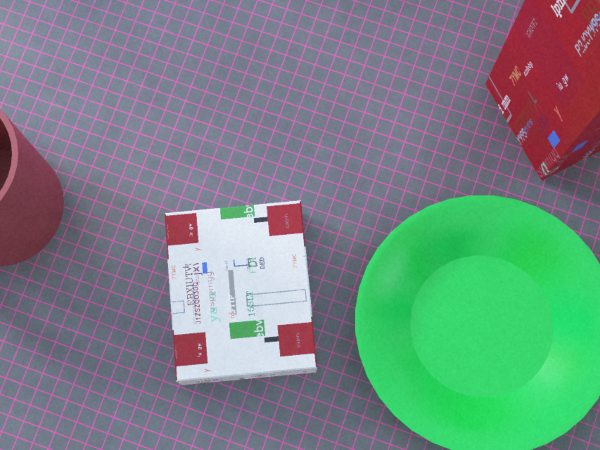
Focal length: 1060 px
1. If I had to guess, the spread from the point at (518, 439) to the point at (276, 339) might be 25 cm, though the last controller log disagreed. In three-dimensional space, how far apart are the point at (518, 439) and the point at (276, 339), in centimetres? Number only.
14
